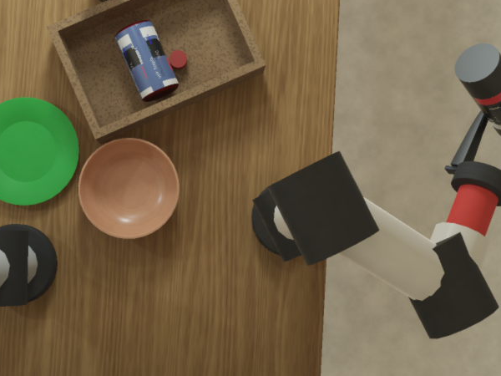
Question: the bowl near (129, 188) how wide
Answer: 0.5 ft.

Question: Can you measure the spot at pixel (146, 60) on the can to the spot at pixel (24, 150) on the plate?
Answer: 0.9 ft.

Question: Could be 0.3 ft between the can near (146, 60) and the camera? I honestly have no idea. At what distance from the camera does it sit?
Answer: 5.1 ft.

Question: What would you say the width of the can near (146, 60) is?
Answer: 0.2 ft.

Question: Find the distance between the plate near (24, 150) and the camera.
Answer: 5.3 ft.

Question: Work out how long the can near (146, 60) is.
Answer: 0.4 ft.

